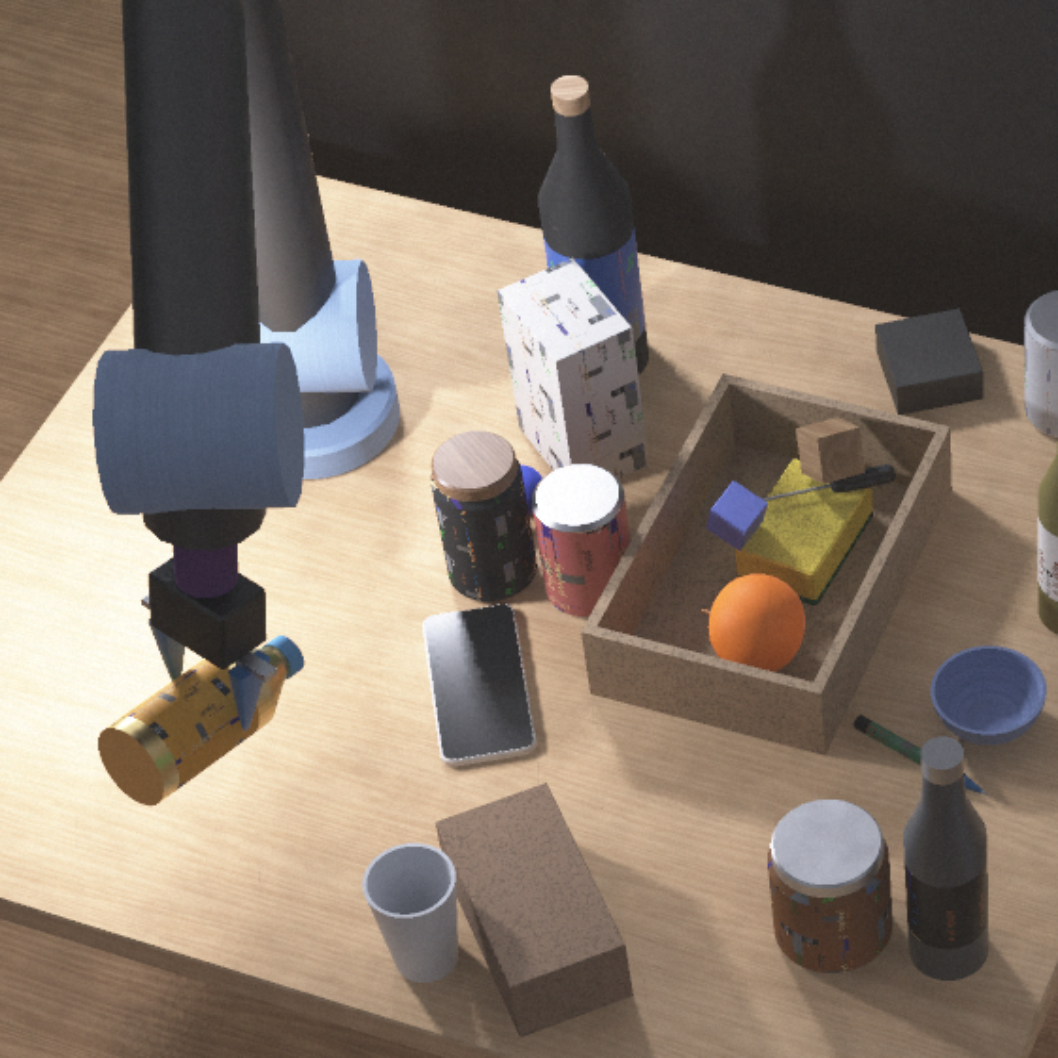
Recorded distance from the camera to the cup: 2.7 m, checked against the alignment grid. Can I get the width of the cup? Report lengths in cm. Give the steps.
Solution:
Depth ≈ 270.0 cm (as stated)
Opposite edges: (373, 914), (454, 911)
Size in pixels = √((454 - 373)² + (914 - 911)²) = 81 px
Focal length ≈ 3480 px
True size = depth · size in pixels / focal length = 270.0 · 81 / 3480 = 6.3 cm
